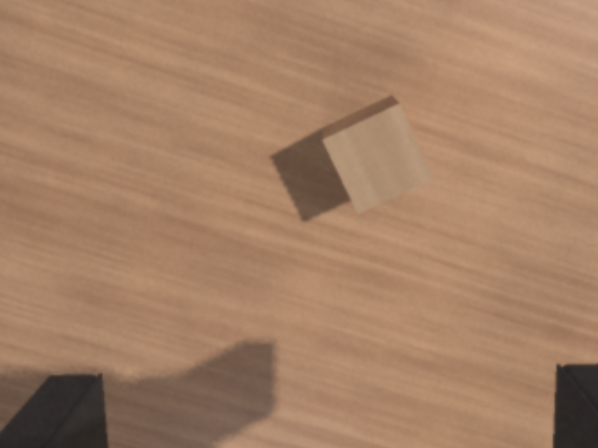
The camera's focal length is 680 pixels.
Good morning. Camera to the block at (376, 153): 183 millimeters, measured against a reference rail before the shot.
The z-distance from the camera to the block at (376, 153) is 183 millimeters.
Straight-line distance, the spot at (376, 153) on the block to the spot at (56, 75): 98 millimeters.
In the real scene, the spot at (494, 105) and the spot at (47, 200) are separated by 139 millimeters, point to point.
